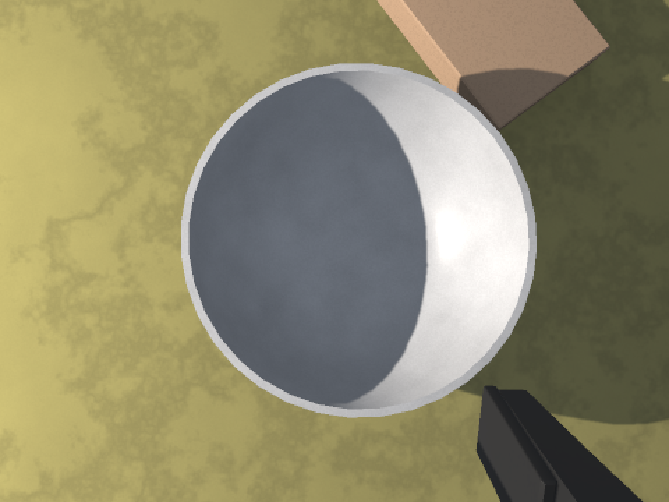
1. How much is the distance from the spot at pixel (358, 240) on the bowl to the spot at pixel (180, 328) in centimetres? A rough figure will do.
About 9 cm apart.
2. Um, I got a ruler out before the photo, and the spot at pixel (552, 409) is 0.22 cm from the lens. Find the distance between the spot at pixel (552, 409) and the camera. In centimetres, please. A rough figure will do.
About 28 cm, going by the photo. Is 0.22 cm a typo?
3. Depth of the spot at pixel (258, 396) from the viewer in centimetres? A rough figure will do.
28 cm, roughly.
